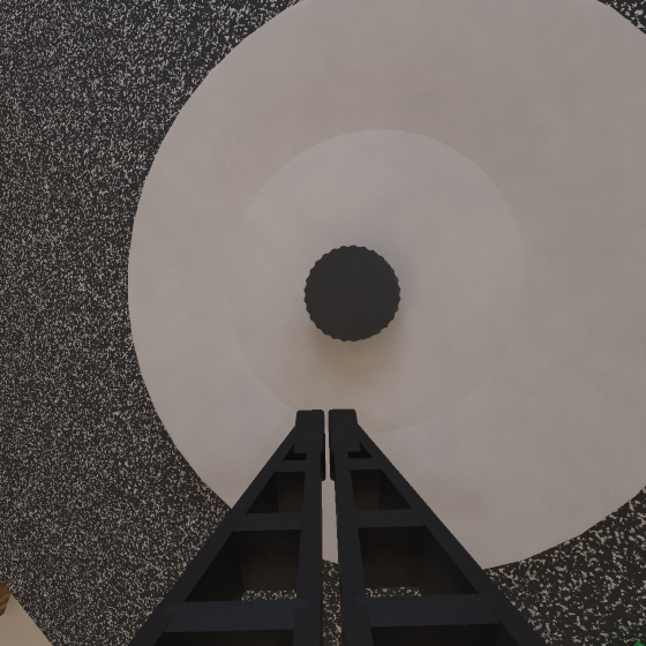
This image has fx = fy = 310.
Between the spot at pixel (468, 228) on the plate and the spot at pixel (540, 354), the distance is 2.4 in.
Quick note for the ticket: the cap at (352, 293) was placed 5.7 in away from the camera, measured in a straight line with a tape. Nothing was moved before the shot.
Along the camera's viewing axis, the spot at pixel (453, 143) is 5.6 in out.
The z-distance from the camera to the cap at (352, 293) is 5.7 in.
